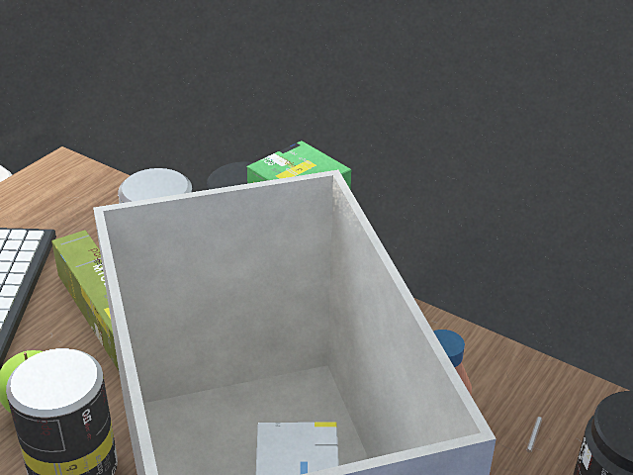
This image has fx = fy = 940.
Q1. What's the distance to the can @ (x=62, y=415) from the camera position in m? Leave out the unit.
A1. 0.714

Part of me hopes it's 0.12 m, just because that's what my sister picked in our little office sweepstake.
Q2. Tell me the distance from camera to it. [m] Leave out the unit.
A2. 0.714

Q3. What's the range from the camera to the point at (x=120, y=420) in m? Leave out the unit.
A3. 0.85

